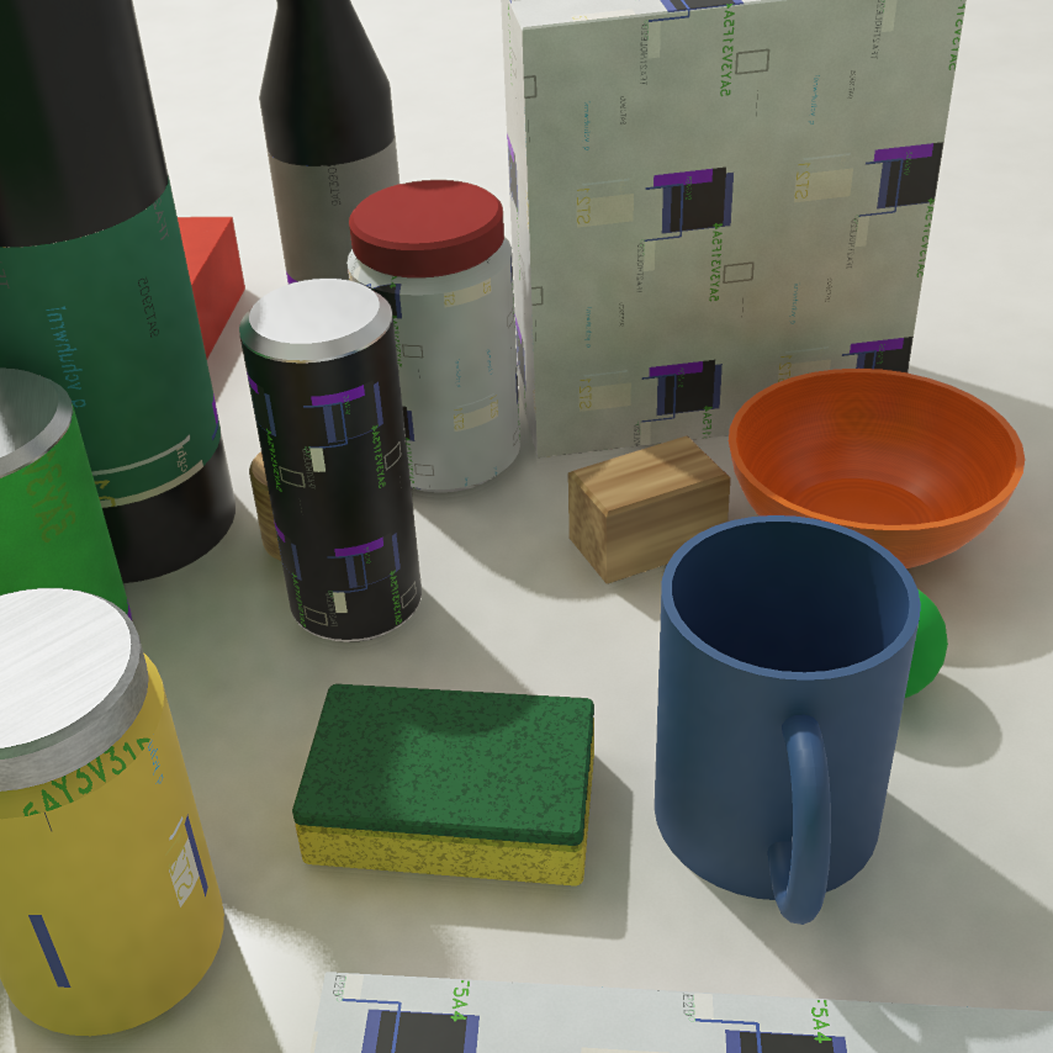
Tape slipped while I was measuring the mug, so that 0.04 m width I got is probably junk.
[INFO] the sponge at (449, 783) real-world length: 0.09 m.
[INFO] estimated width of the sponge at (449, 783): 0.06 m.
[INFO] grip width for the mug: 0.07 m.
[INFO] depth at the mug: 0.38 m.
